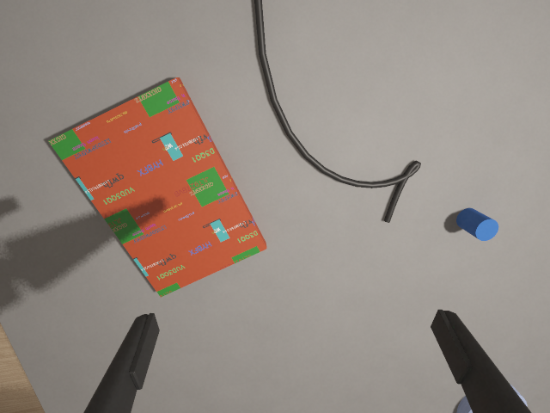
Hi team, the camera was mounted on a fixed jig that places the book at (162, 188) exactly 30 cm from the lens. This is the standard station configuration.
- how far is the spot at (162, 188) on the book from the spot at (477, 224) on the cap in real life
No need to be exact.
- ~31 cm
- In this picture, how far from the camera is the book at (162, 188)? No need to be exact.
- 30 cm
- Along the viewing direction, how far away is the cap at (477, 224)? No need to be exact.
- ~33 cm
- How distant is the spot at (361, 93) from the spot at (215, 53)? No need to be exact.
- ~13 cm
